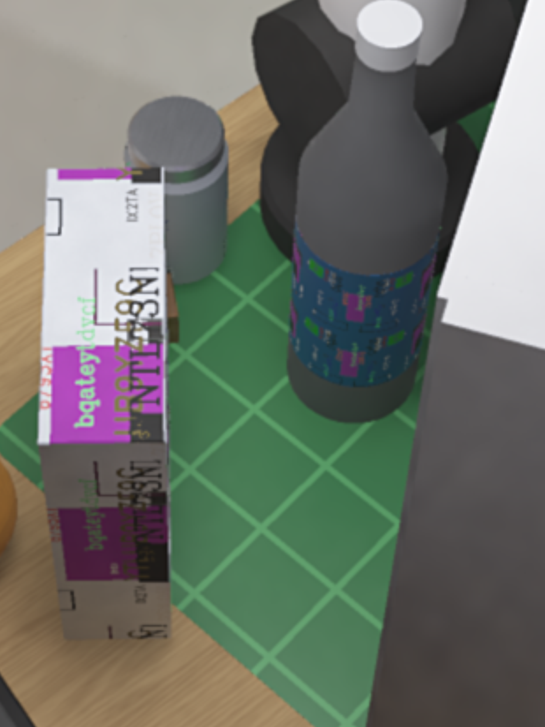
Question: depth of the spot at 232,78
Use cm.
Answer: 241.9

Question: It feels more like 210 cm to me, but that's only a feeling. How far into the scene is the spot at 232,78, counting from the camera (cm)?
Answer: 241.9

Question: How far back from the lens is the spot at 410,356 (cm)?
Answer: 113.6

